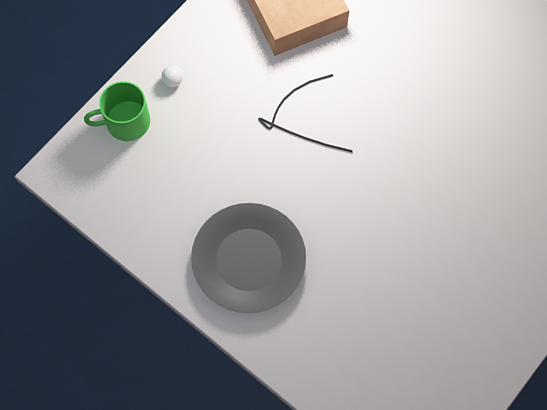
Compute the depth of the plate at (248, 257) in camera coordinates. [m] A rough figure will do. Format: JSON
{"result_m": 1.9}
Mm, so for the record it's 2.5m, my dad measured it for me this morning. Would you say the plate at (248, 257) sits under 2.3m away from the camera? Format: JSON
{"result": false}
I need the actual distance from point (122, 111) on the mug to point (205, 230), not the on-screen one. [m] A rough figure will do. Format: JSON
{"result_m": 0.4}
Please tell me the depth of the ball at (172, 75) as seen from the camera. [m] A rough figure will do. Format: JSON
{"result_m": 2.6}
